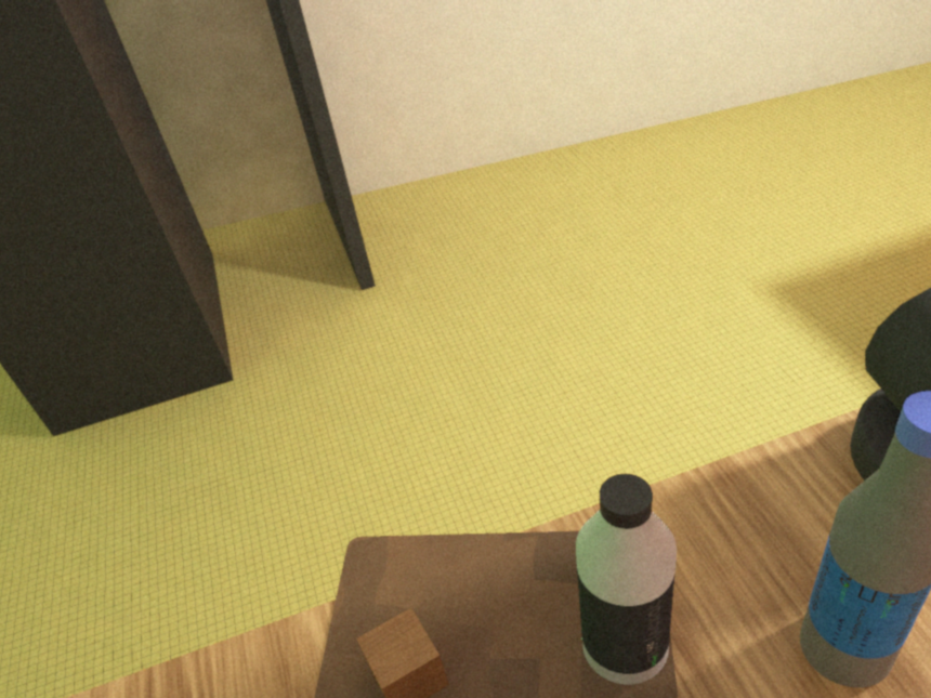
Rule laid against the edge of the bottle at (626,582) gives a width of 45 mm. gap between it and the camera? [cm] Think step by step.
True span ≈ 4.5 cm (your figure)
Edges: (578, 578), (673, 578)
Span in the image = 673 − 578 = 95 px
Focal length ≈ 780 px
Distance = focal length × true span ÷ span in the image = 780 × 4.5 ÷ 95 = 36.9 cm
